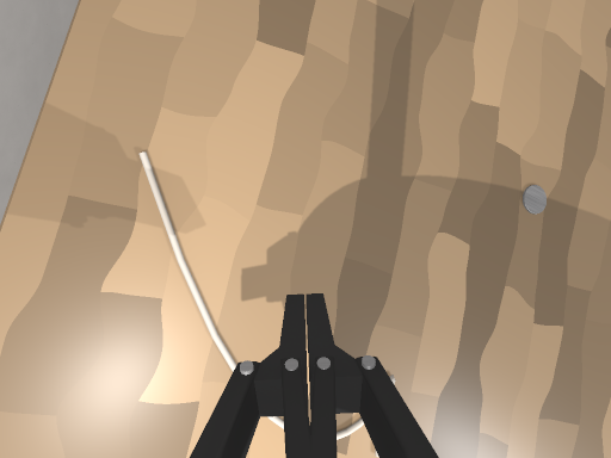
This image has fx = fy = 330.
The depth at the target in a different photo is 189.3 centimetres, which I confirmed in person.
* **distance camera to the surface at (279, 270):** 20.3 centimetres
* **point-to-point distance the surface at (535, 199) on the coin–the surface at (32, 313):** 33.6 centimetres
